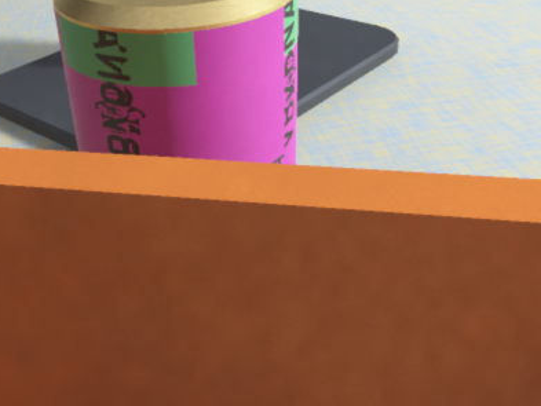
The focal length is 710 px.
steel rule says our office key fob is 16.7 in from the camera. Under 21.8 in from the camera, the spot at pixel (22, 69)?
yes
